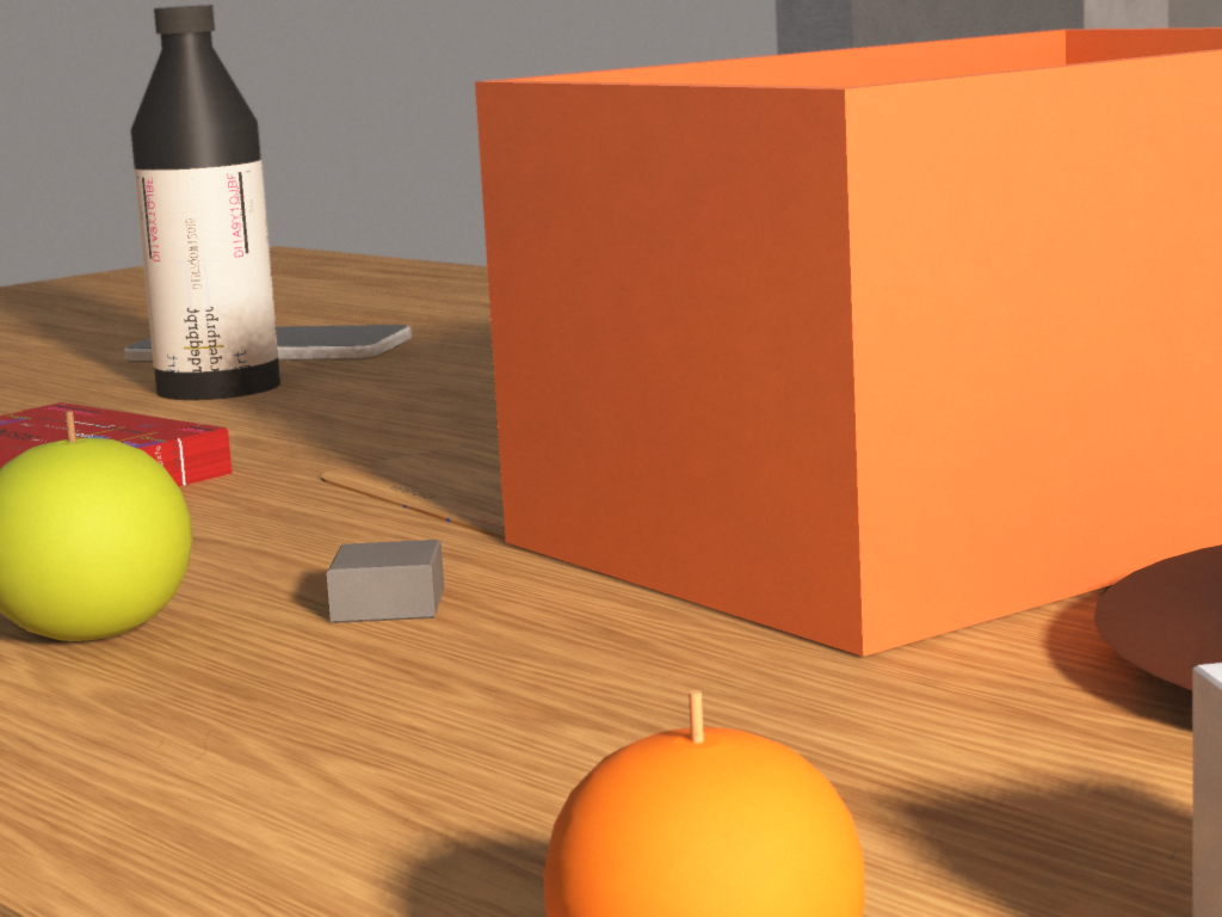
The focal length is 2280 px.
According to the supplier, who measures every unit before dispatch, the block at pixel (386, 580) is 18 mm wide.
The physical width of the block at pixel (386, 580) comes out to 18 mm.
